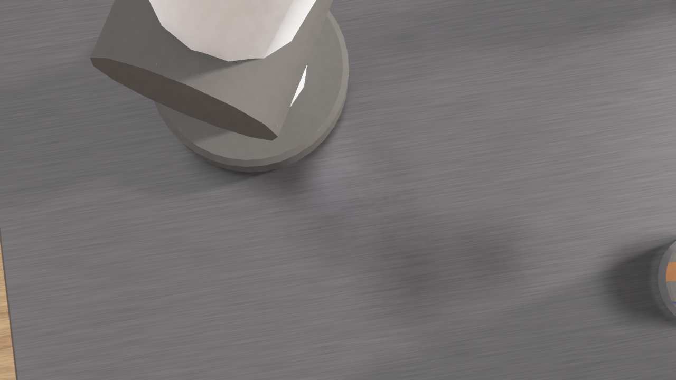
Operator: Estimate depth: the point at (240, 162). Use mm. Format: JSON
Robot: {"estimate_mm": 568}
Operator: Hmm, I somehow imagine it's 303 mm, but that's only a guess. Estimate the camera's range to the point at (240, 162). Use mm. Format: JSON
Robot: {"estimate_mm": 568}
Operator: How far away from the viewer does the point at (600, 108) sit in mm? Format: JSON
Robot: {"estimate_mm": 608}
